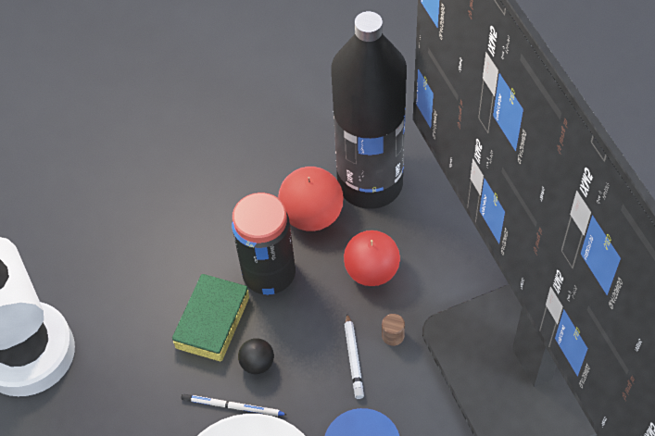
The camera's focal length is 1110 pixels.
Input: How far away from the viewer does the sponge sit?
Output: I'd estimate 1.34 m.
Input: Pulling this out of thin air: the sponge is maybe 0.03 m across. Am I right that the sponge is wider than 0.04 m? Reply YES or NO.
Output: YES
